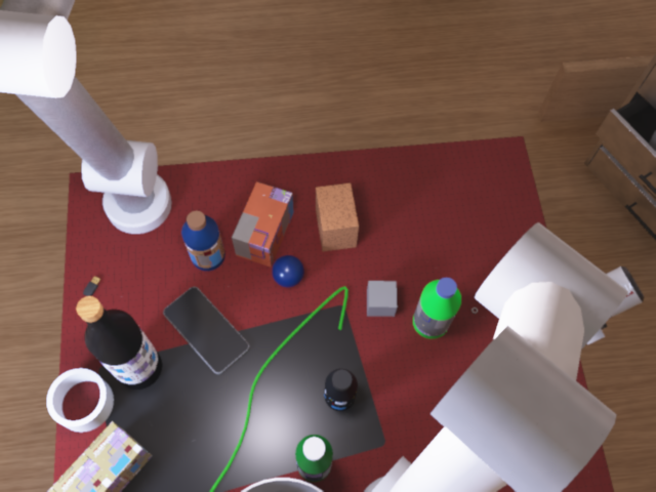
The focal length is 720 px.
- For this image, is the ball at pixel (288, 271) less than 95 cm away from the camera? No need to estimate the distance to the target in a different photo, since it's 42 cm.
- no
